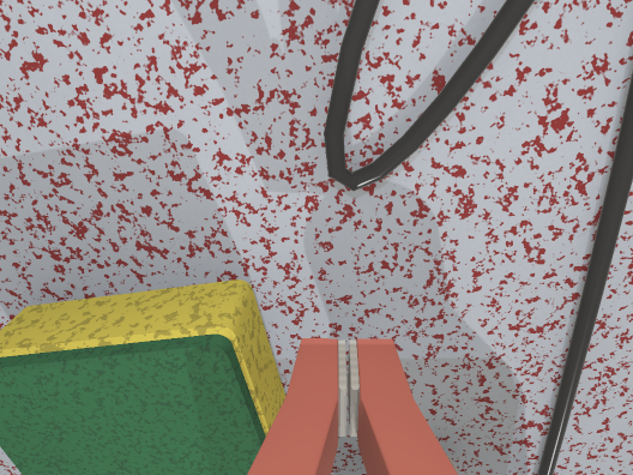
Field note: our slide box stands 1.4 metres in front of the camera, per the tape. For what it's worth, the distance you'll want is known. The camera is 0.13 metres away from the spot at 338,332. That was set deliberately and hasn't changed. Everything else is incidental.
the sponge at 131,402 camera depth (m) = 0.11
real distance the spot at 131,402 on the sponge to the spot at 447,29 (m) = 0.11
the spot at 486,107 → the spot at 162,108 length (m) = 0.07
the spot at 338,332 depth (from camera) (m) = 0.13
